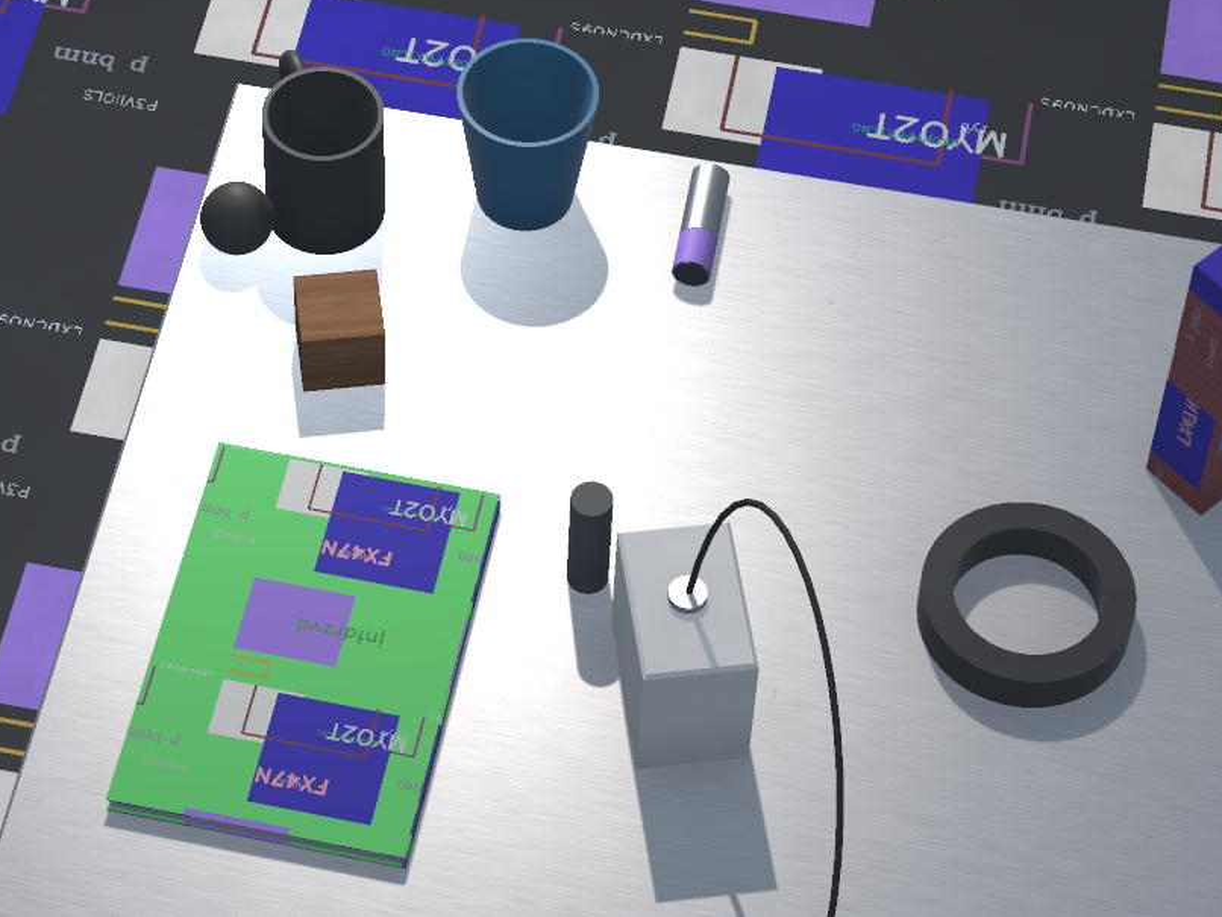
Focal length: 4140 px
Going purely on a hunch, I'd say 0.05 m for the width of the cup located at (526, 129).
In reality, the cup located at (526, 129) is 0.07 m wide.
